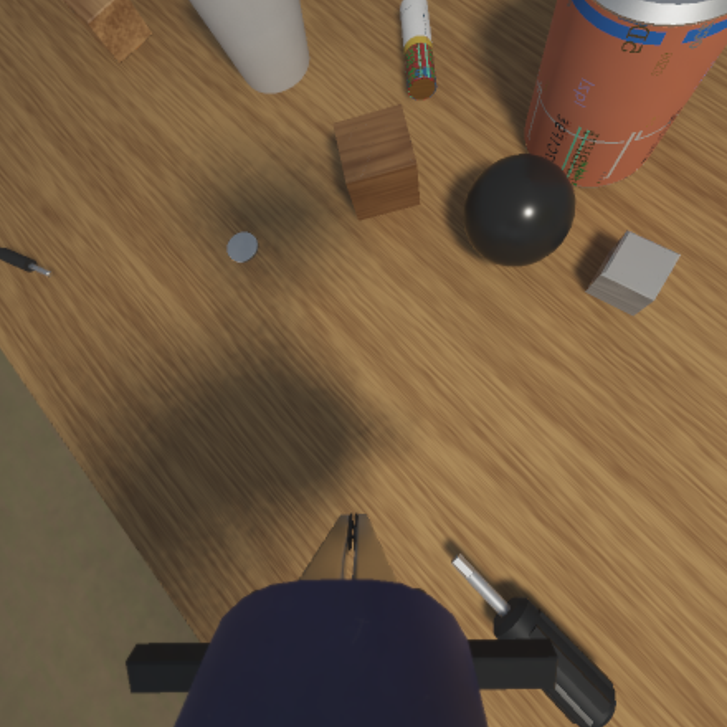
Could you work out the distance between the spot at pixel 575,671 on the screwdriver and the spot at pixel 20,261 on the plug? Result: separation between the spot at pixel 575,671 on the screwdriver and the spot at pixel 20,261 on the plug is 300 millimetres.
300 millimetres
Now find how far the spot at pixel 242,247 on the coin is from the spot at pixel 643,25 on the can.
about 171 millimetres
